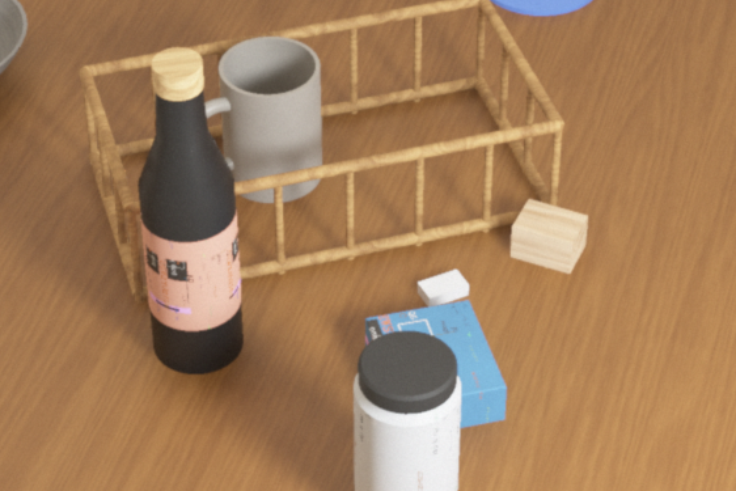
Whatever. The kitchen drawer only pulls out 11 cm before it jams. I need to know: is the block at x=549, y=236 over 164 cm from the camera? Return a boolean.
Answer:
False
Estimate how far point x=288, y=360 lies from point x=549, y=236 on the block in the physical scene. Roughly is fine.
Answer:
20 cm
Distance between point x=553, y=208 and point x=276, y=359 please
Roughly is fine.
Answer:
22 cm
